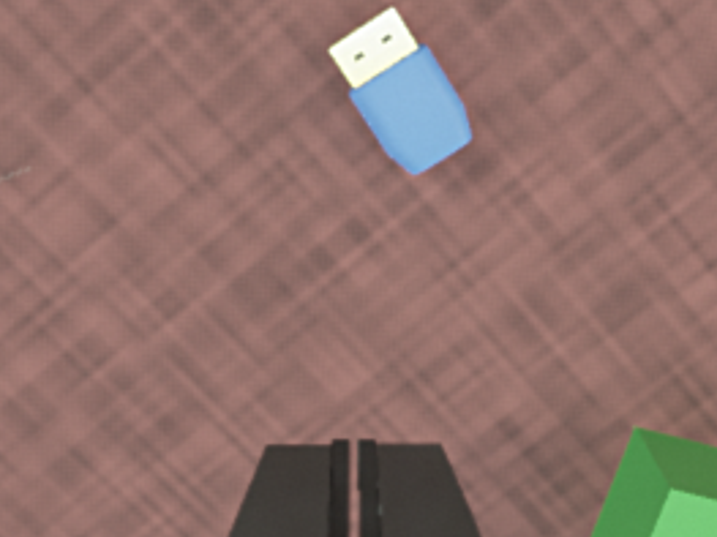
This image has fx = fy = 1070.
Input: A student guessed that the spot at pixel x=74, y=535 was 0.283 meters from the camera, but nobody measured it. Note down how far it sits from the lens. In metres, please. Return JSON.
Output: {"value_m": 0.241}
